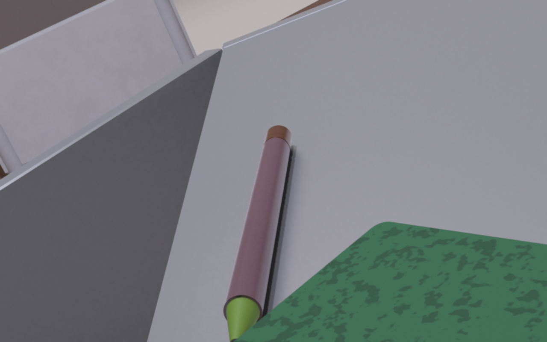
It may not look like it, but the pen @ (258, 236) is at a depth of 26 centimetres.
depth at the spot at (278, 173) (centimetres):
30
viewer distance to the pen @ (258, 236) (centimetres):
26
